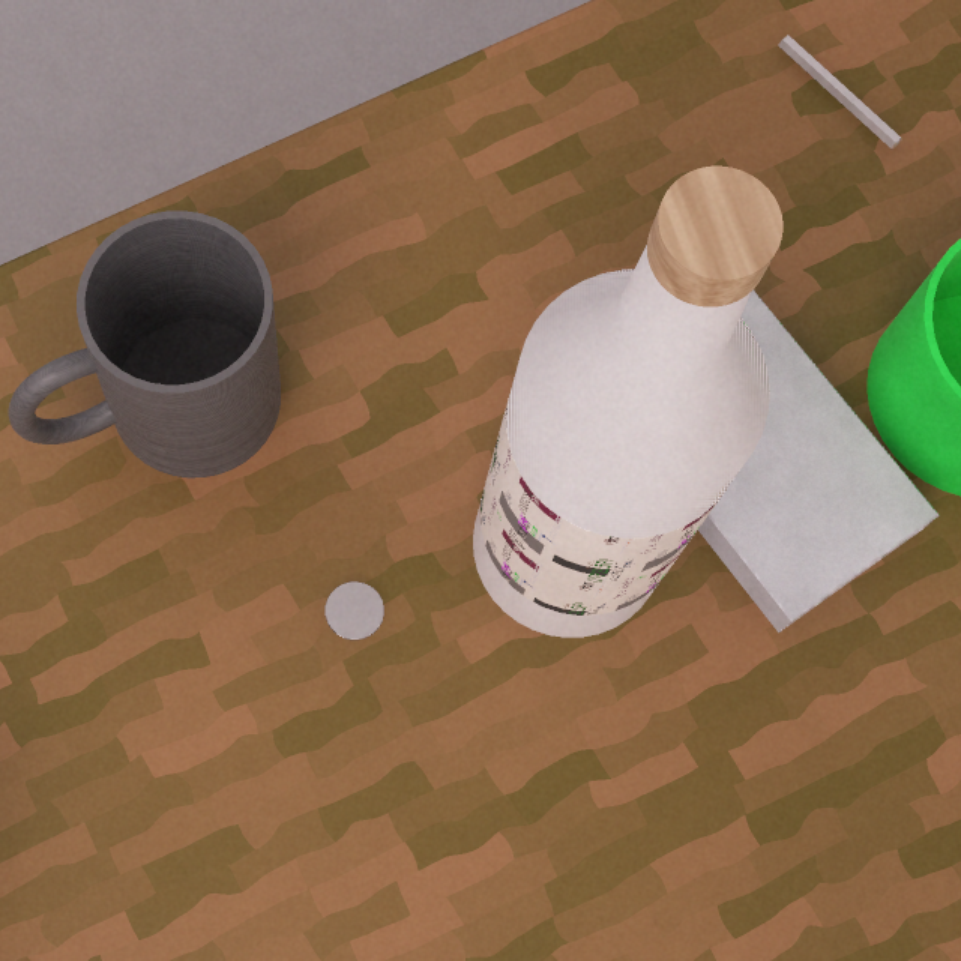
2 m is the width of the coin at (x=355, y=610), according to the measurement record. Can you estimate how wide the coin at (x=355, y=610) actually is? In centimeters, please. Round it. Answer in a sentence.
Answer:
It looks closer to 2 centimeters, so I'd double-check that 2 m.
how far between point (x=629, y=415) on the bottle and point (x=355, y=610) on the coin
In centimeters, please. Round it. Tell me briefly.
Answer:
Estimated: 23 centimeters.
